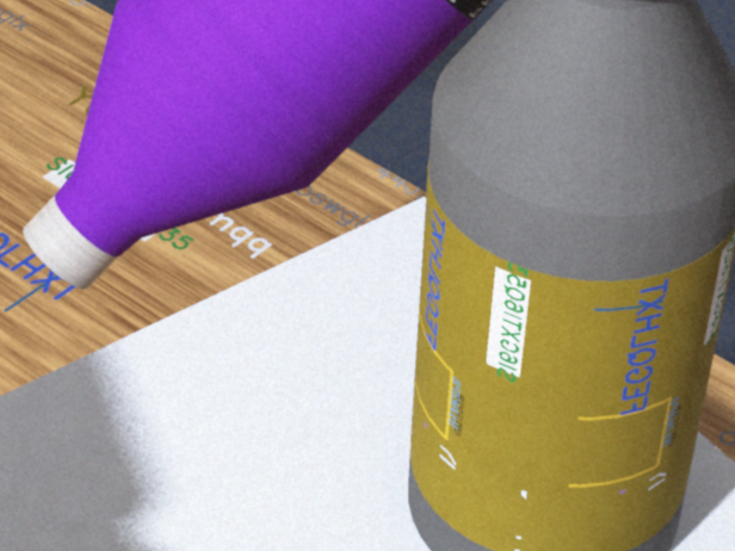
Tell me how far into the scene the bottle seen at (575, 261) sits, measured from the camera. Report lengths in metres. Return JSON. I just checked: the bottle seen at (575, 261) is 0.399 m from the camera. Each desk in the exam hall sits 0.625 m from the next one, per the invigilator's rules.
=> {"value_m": 0.399}
